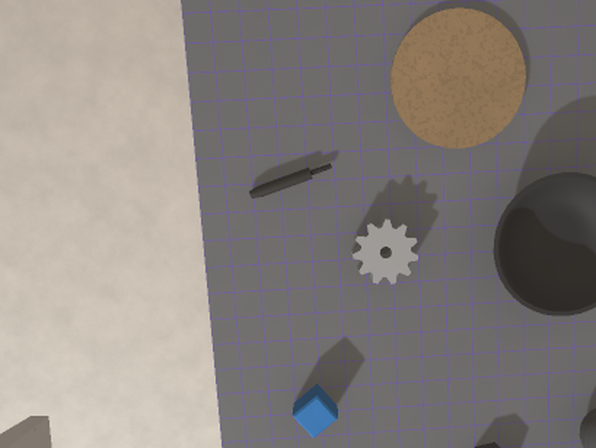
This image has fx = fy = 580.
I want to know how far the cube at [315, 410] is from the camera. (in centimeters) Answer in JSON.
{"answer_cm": 37.7}
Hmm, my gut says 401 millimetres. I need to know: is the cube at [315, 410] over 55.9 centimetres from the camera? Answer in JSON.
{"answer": false}
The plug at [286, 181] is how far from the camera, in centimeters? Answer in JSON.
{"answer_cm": 37.1}
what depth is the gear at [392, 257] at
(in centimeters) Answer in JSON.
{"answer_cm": 36.6}
